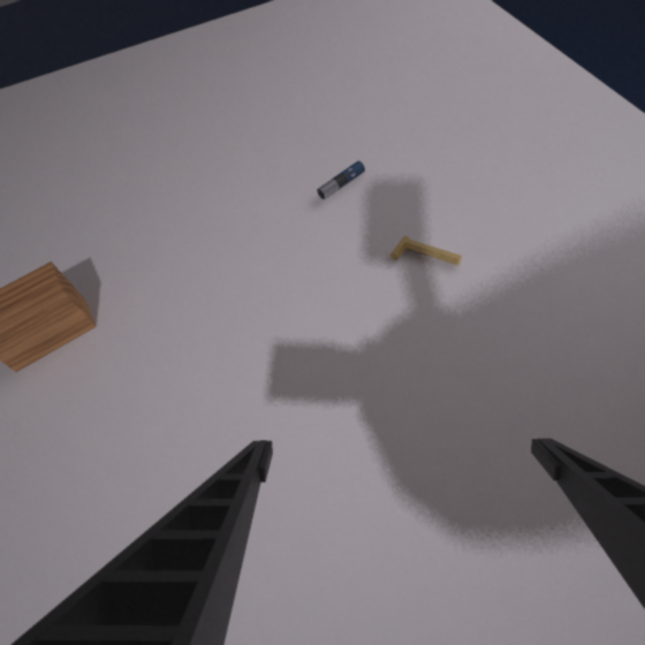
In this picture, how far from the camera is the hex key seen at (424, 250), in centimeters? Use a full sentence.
Measured from the camera, the hex key seen at (424, 250) is 33.6 centimeters away.
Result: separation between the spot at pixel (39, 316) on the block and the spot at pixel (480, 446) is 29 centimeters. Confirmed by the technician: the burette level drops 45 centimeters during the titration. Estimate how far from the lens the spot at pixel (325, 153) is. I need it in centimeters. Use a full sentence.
The spot at pixel (325, 153) is at a depth of 43.3 centimeters.
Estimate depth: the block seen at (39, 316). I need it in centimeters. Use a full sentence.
Seen from the camera, the block seen at (39, 316) lies at a depth of 33 centimeters.
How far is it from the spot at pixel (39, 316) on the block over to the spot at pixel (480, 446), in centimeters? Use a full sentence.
The straight-line distance between the spot at pixel (39, 316) on the block and the spot at pixel (480, 446) is 29 centimeters.
